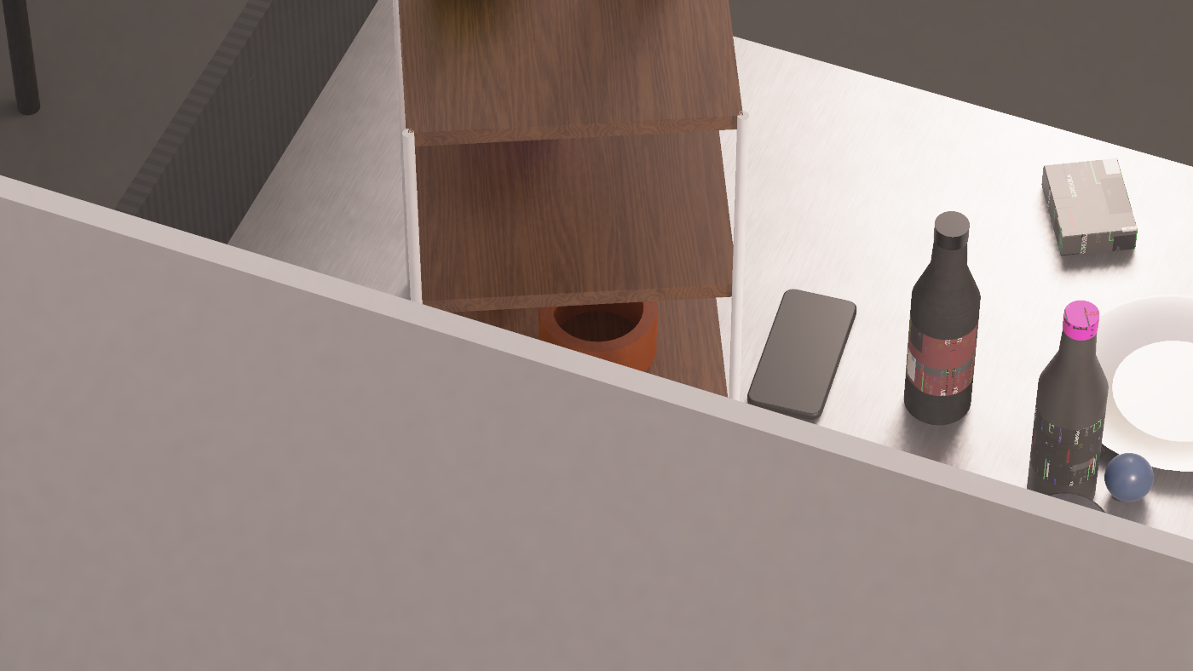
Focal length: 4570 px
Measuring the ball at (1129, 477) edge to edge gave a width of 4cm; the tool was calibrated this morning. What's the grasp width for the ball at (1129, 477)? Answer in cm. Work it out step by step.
Physical size ≈ 4.0 cm, as given
So the width is 4.0 cm.
